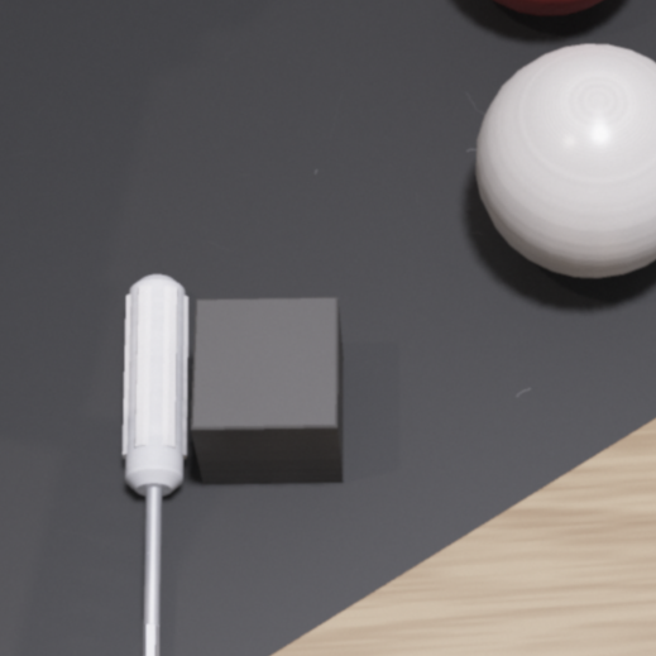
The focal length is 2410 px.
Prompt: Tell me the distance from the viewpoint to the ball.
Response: 657mm.

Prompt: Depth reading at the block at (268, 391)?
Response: 650mm.

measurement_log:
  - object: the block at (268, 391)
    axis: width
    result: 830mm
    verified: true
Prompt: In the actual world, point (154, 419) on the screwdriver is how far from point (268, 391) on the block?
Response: 40mm.

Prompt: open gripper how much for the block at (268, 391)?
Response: Roughly 41mm. The 830mm figure must have the wrong number or unit.

